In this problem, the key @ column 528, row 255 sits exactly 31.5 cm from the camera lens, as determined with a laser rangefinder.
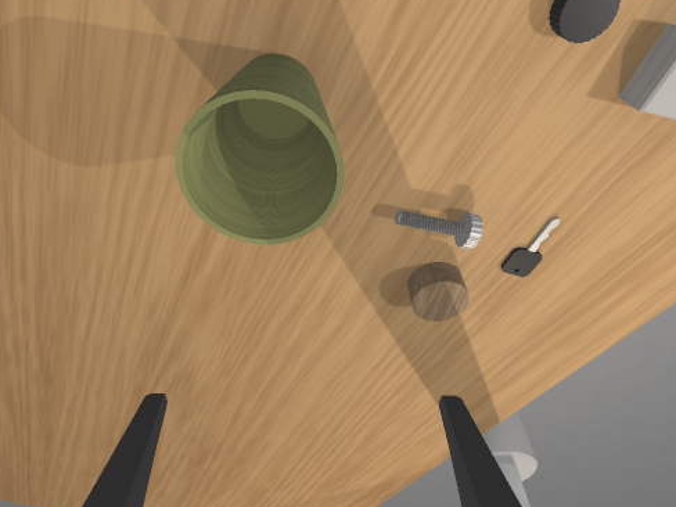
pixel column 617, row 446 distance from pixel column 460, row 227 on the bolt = 234 cm
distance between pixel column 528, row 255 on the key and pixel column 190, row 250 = 23.9 cm
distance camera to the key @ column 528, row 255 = 31.5 cm
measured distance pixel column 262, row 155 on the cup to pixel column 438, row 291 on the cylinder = 15.4 cm
